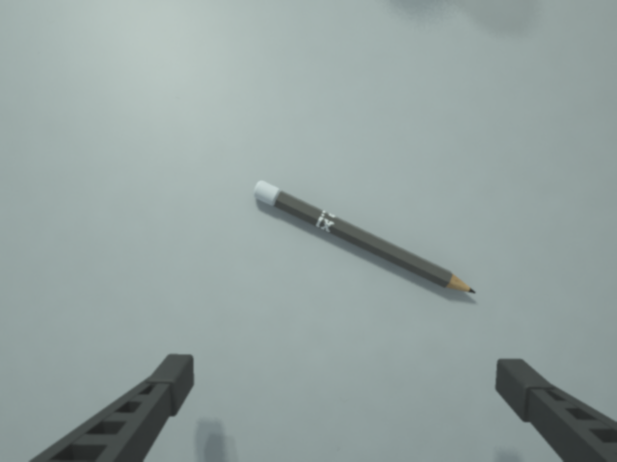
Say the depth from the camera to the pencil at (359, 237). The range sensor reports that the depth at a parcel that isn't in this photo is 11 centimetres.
About 16.4 centimetres
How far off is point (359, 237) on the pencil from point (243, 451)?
About 8.9 centimetres
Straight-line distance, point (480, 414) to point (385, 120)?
About 12.8 centimetres
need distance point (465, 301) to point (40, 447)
About 16.5 centimetres
